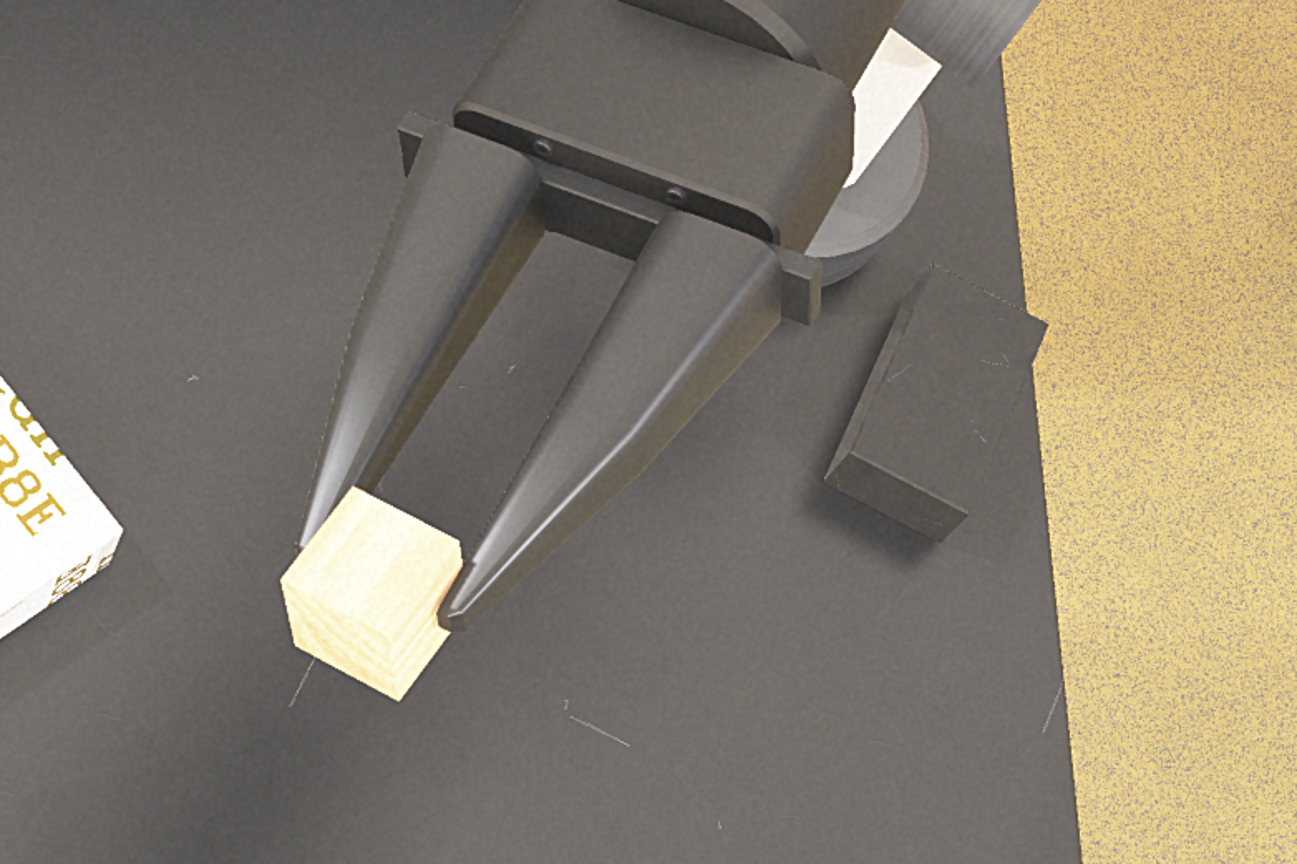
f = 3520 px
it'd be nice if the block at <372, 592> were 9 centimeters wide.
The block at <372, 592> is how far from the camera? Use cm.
75 centimeters, roughly.

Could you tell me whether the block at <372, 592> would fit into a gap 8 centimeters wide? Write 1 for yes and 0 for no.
1

